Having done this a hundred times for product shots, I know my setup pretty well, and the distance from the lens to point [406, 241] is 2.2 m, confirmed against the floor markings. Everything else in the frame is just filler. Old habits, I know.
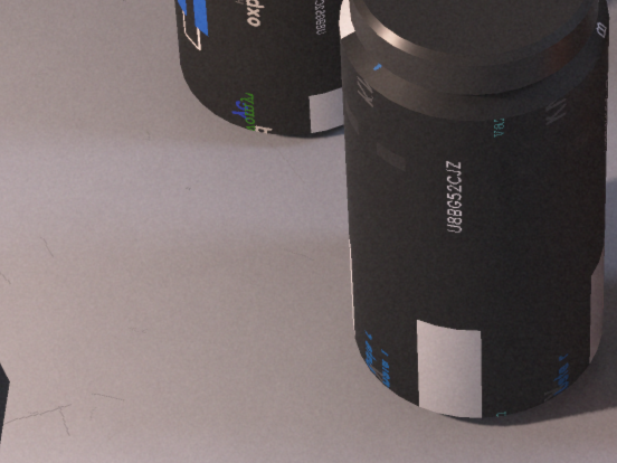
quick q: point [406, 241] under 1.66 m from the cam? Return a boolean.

false

